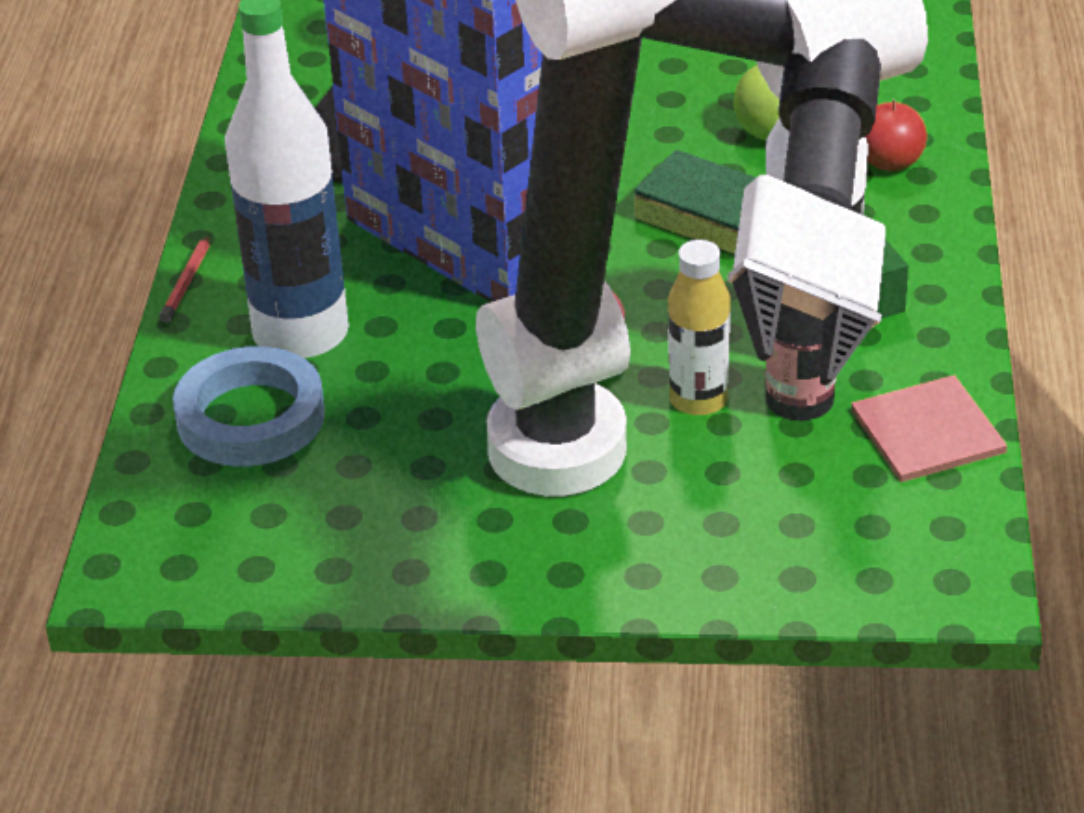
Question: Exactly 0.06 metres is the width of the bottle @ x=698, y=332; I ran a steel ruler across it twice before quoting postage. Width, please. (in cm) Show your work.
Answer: Physical span = 6.0 cm (as stated)
No estimate is needed, so the answer is 6.0 cm.
